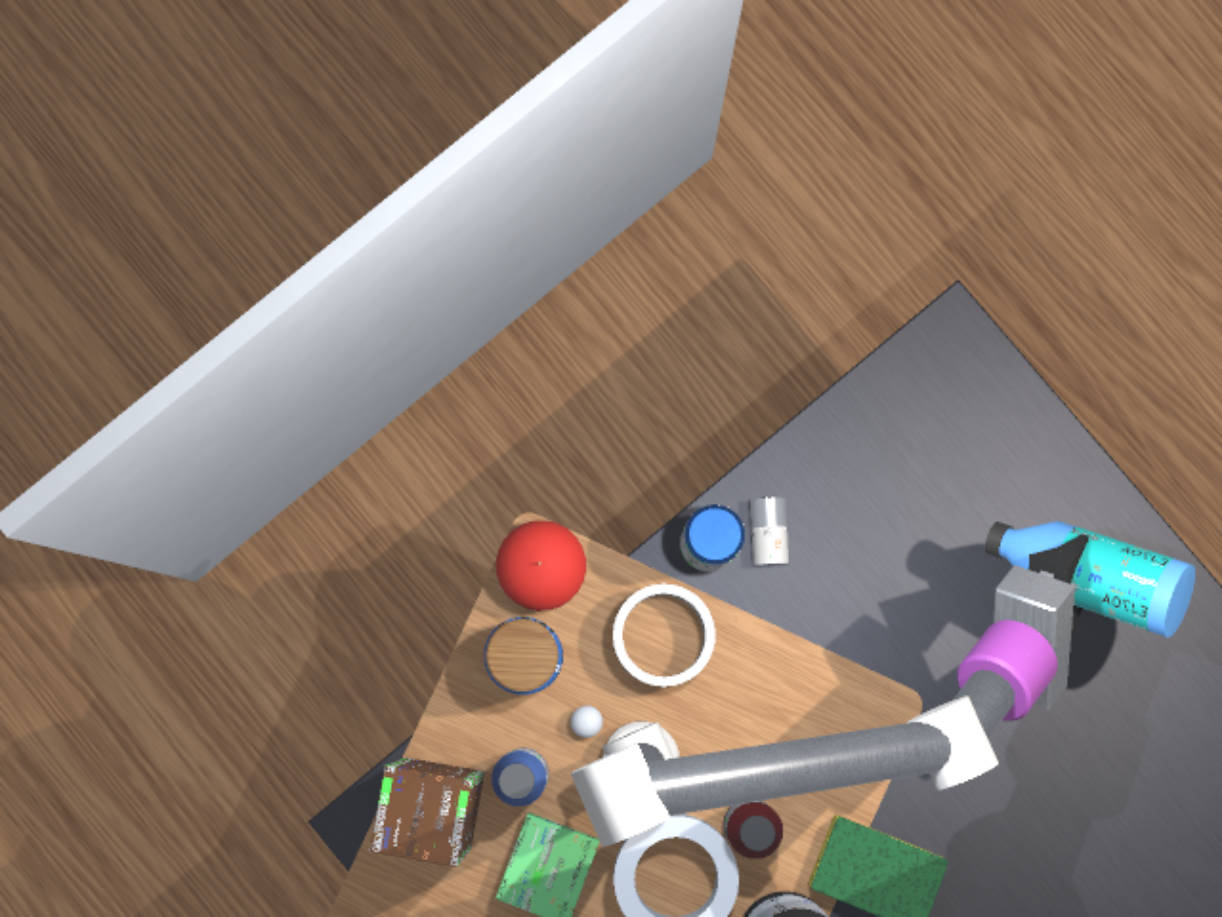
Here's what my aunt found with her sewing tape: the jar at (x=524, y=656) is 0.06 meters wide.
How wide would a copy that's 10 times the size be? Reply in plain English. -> That comes to 0.6 meters.
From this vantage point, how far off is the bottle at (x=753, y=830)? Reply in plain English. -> Depth: 1.74 meters.
